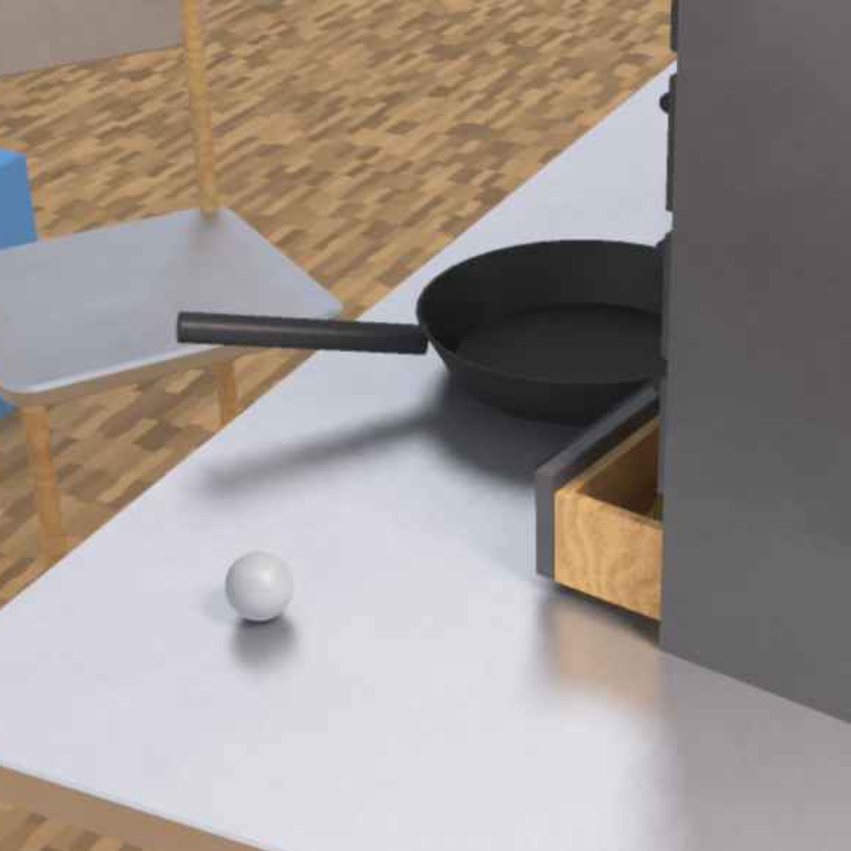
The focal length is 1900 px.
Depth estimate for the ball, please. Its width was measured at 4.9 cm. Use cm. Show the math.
Real size = 4.9 cm (as stated)
Edges: (224, 585), (294, 585)
Size in pixels = 294 - 224 = 70 px
Depth = focal length * real size / size in pixels = 1900 * 4.9 / 70 = 133.0 cm
